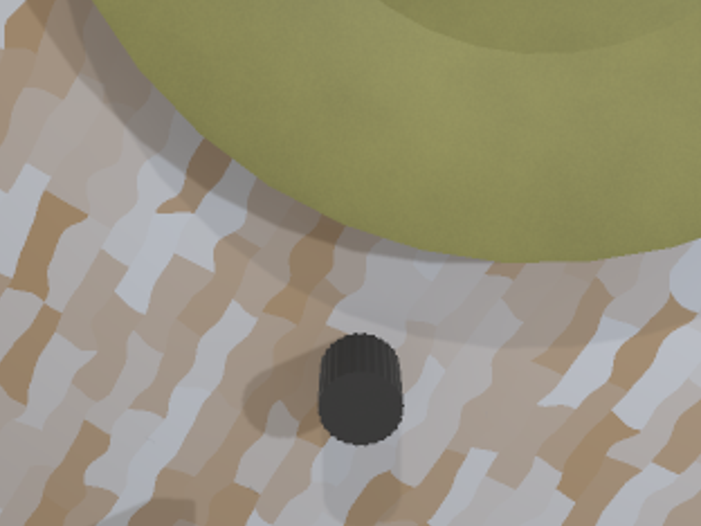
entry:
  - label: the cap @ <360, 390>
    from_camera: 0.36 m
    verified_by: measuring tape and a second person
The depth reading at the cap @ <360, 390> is 0.36 m.
